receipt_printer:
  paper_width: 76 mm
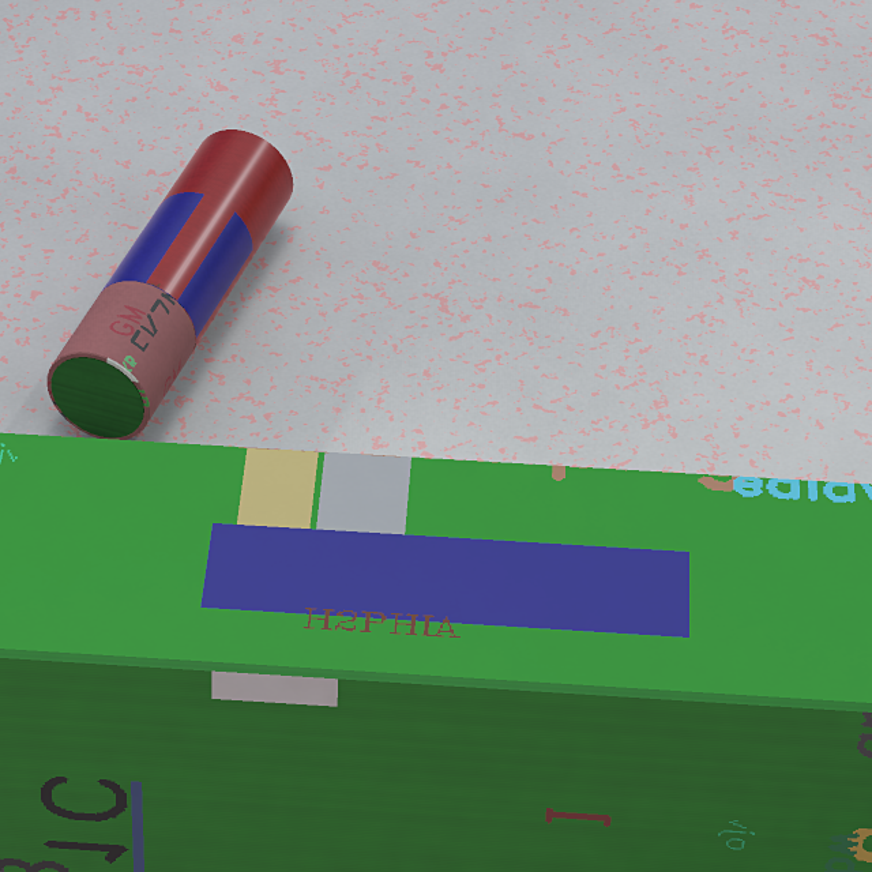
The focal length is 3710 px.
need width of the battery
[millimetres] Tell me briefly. Somewhere near 18 mm.
